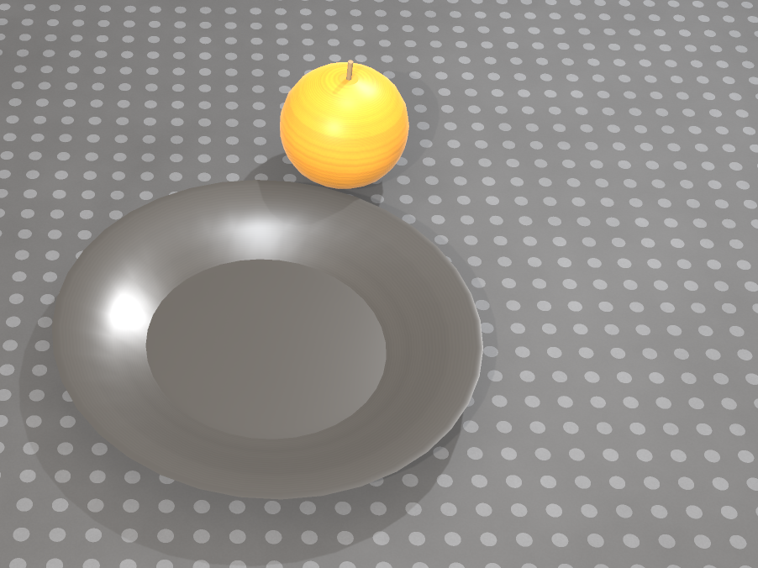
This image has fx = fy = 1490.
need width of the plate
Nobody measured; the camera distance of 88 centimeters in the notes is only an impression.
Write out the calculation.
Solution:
Distance from the camera ≈ 64.1 cm
Endpoints: (53, 339), (481, 339)
Size in the image = 481 - 53 = 428 px
Physical size = distance from the camera · size in the image / focal length = 64.1 · 428 / 1490 = 18.4 cm
